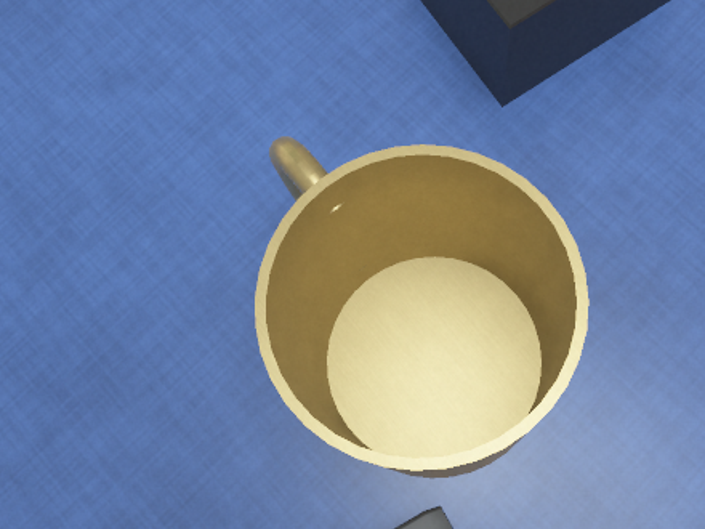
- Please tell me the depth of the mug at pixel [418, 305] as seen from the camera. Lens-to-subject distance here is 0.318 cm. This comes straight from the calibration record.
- I think there's been a mix-up: it looks like 0.318 metres, not 0.318 cm.
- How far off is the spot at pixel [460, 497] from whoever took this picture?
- Roughly 0.3 metres.
